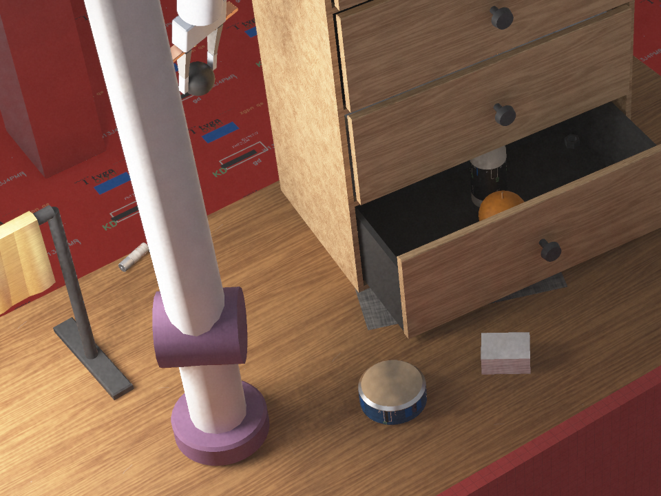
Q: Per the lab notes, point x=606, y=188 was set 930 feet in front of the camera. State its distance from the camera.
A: Roughly 7.5 feet. The 930 feet figure must have the wrong number or unit.
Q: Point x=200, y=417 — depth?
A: roughly 7.1 feet
